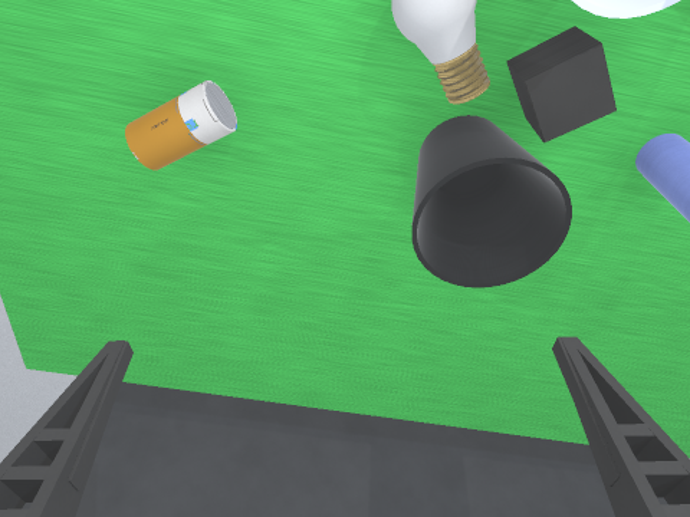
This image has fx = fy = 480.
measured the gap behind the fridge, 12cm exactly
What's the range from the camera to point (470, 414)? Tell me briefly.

It's roughly 50.6cm from the lens.

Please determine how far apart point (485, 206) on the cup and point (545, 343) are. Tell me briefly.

It's about 18.4cm.

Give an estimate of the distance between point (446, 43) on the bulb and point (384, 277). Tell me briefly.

Around 19.5cm, point to point.

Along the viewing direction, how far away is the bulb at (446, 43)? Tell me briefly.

Looks like 24.7cm.

